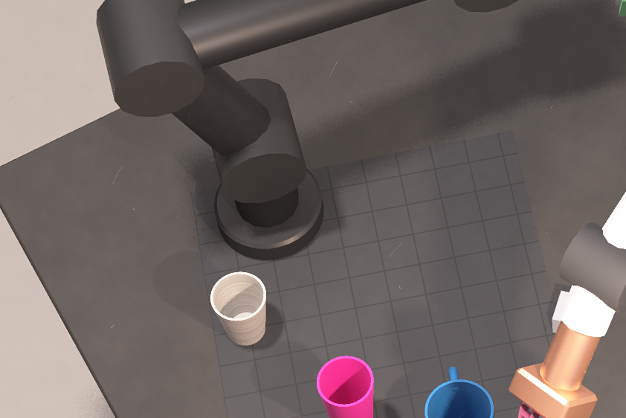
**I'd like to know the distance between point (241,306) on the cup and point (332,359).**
Around 0.7 feet

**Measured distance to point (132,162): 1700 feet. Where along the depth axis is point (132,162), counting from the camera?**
1700 feet can't be right. It looks like about 11.4 feet.

